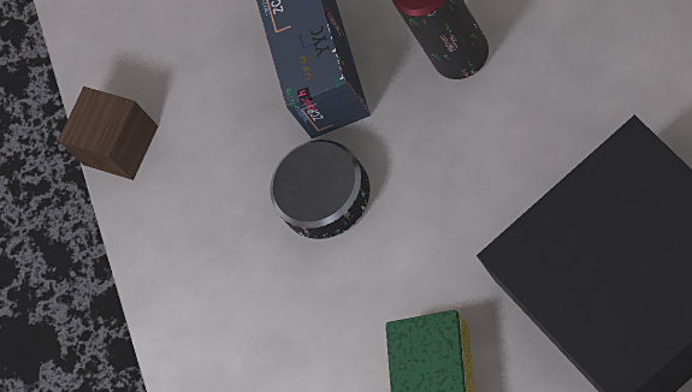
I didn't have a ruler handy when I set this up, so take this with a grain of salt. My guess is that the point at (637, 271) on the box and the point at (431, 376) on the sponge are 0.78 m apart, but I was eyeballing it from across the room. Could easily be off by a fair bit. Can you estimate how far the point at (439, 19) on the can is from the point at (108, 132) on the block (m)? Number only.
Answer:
0.34
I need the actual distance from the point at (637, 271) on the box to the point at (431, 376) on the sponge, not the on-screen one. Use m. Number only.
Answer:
0.19
